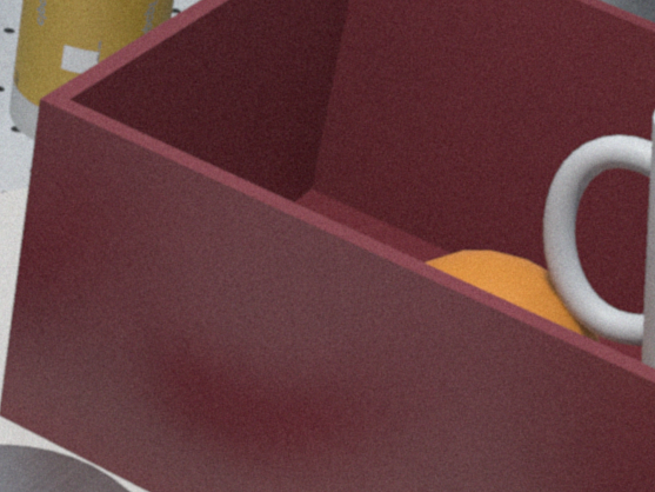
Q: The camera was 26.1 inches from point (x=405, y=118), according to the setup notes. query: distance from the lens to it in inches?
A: 26.1 inches
